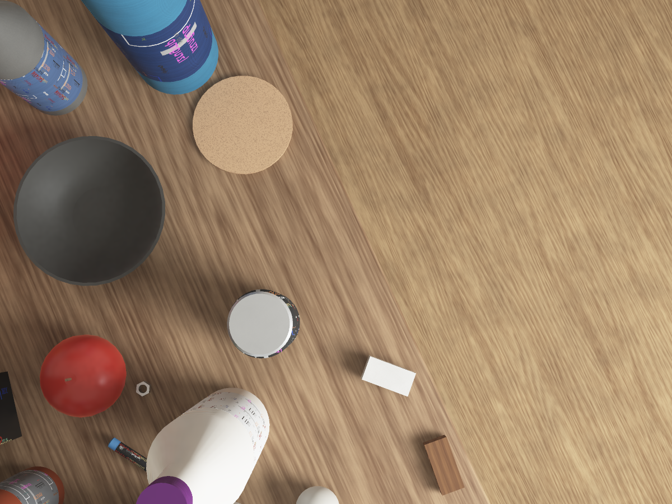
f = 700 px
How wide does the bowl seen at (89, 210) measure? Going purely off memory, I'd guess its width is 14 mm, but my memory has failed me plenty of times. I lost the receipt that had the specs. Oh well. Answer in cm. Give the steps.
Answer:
Depth: about 68.4 cm
Endpoints: (13, 211), (164, 211)
Span in the image = 164 - 13 = 151 px
Actual span = depth * span in the image / focal length = 68.4 * 151 / 700 = 14.8 cm
